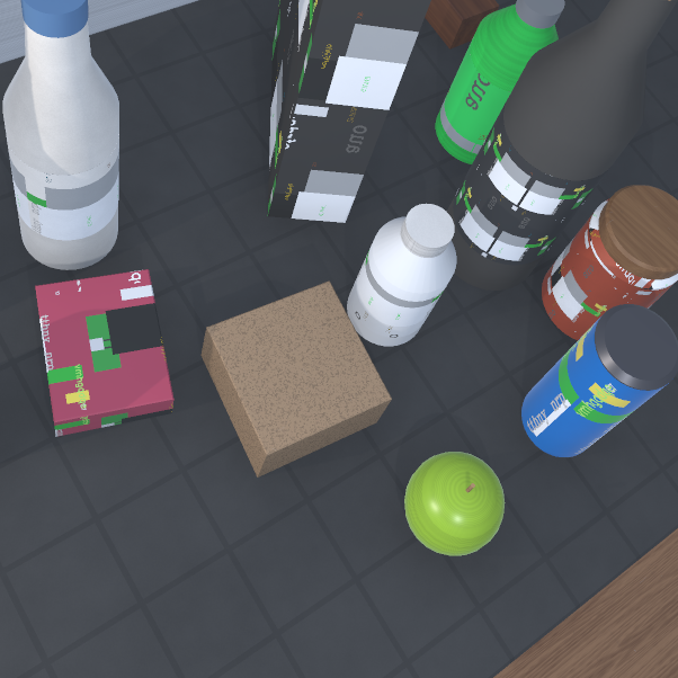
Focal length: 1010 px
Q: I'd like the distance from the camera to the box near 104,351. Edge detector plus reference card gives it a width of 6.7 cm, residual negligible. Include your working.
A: True size ≈ 6.7 cm (as stated)
Opposite edges: (45, 361), (162, 343)
Size in the image = √((162 − 45)² + (361 − 343)²) = 118 px
Depth = focal length × true size ÷ size in the image = 1010 × 6.7 ÷ 118 = 57.3 cm
